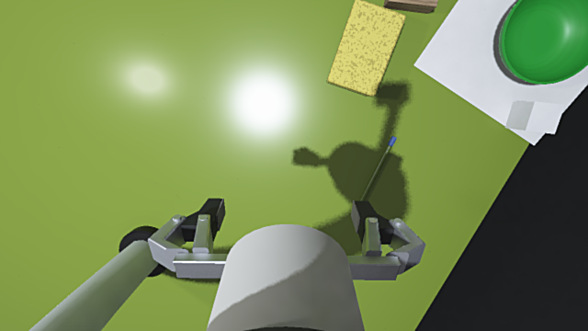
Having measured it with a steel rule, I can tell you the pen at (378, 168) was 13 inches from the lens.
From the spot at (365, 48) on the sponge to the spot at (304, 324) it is 11 inches.
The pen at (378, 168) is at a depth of 13 inches.
